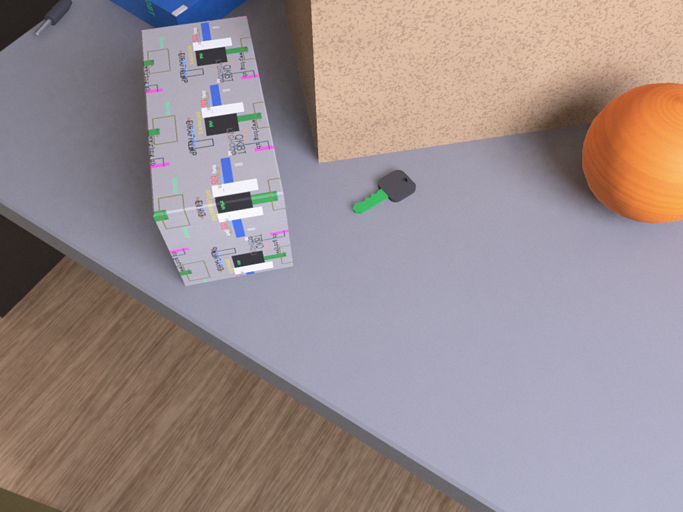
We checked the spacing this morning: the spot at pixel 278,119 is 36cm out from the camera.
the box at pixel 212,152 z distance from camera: 26cm
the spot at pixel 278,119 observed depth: 36cm
